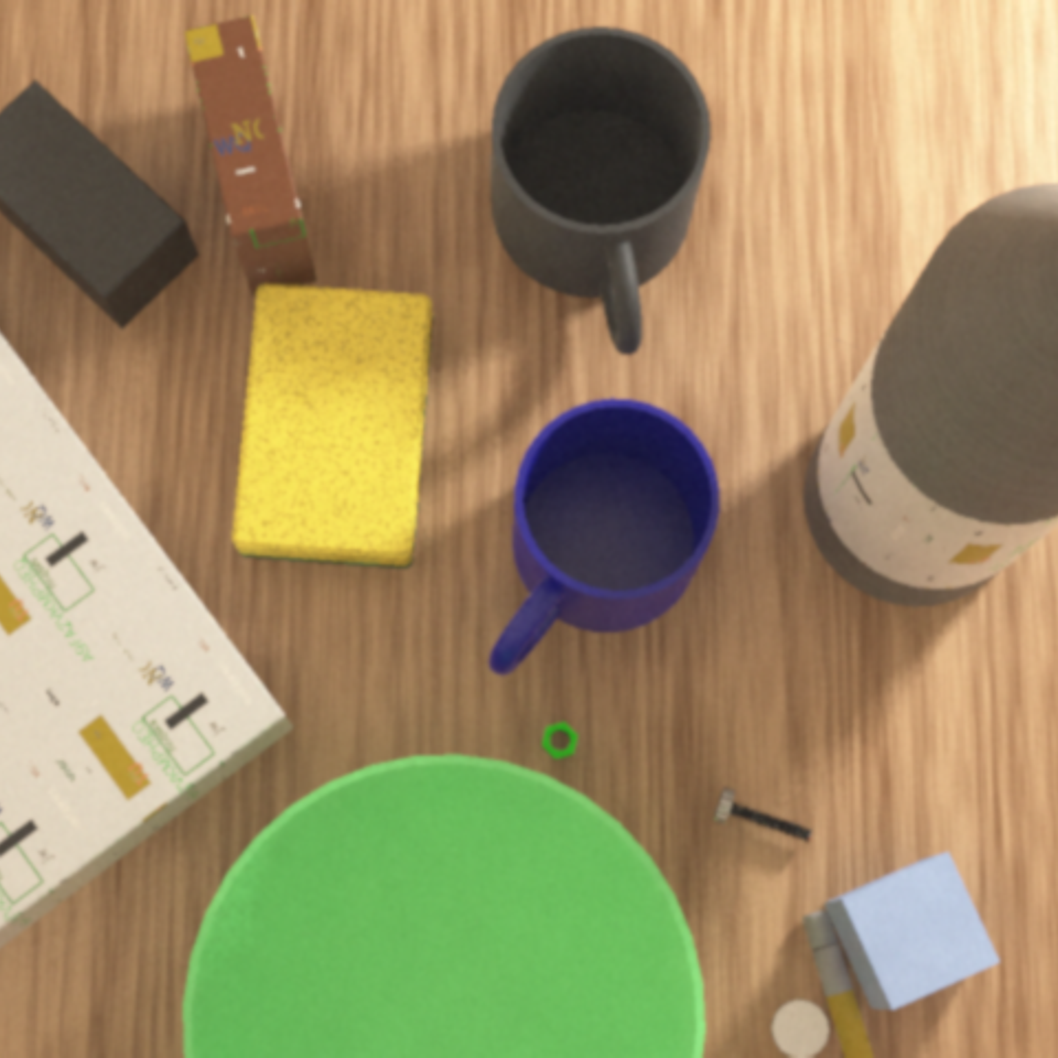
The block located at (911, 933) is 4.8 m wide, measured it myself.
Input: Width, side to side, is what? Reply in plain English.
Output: Roughly 4.8 cm. The 4.8 m figure must have the wrong number or unit.
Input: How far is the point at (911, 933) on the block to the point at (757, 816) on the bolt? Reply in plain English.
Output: Straight line: 7.6 cm.
